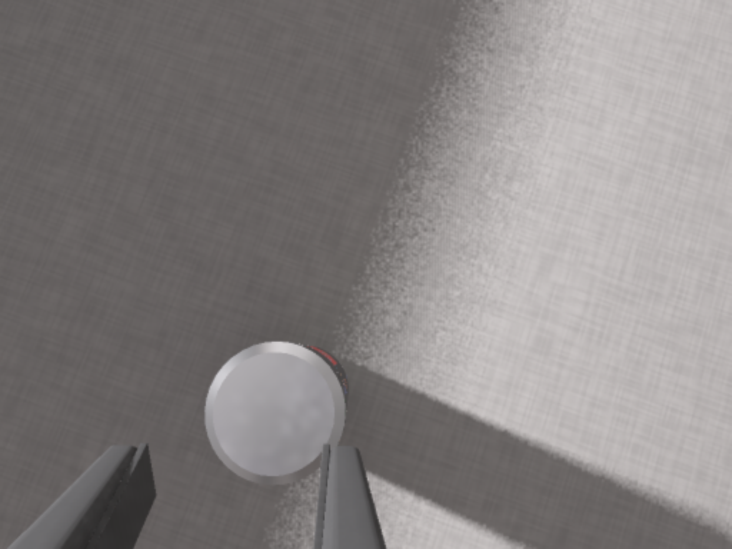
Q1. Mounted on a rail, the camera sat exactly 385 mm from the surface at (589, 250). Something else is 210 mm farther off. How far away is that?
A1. 595 mm

